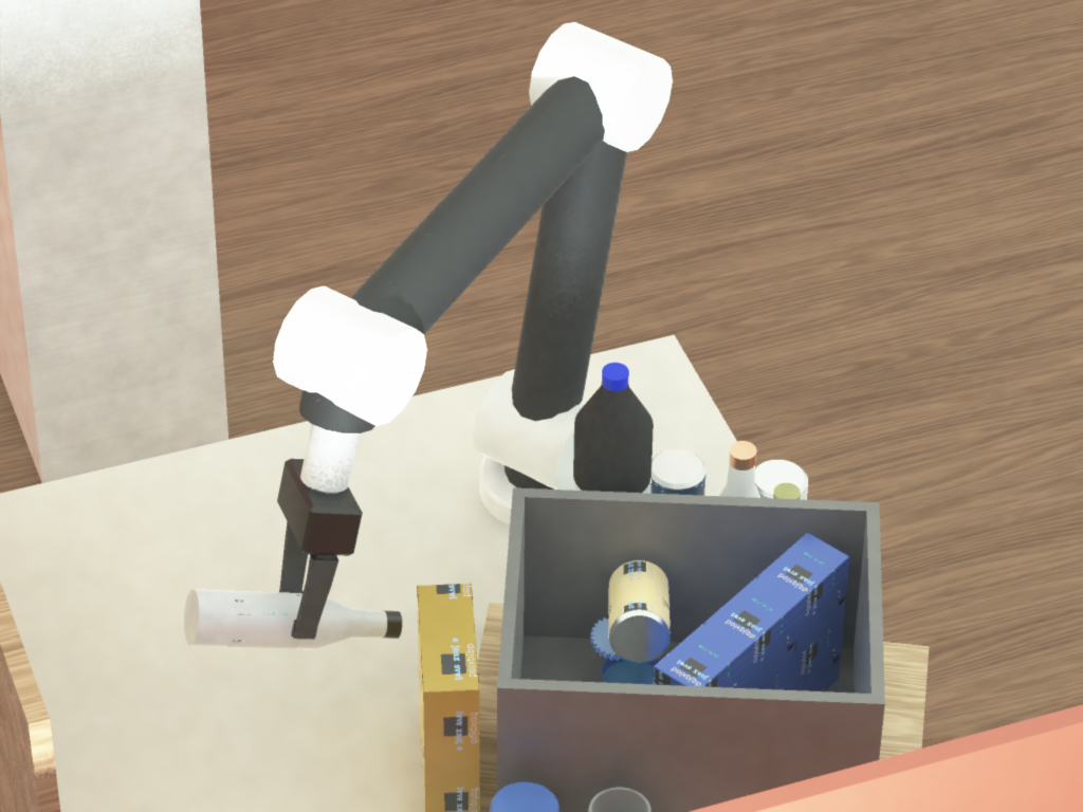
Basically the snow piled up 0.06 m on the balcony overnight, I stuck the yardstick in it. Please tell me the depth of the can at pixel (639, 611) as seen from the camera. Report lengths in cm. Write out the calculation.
Physical size ≈ 6.4 cm
Opposite edges: (609, 612), (668, 612)
Size in the image = 668 − 609 = 59 px
Focal length ≈ 3650 px
Depth = focal length × physical size / size in the image = 3650 × 6.4 / 59 = 395.9 cm
